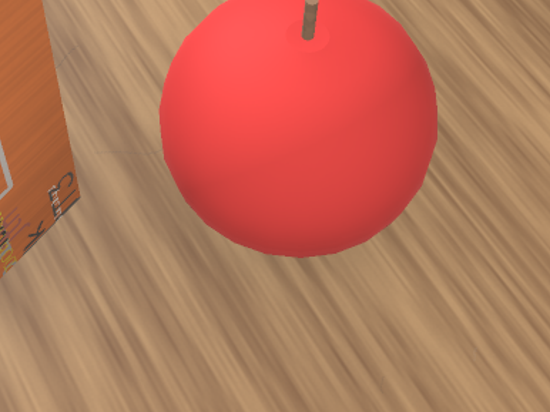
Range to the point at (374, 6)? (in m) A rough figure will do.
Around 0.21 m

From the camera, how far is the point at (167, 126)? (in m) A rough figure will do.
Around 0.21 m

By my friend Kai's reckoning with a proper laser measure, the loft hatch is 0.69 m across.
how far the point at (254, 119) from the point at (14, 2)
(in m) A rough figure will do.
Around 0.05 m

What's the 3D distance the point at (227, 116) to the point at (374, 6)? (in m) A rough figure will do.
Around 0.04 m

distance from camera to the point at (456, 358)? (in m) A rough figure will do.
Around 0.22 m

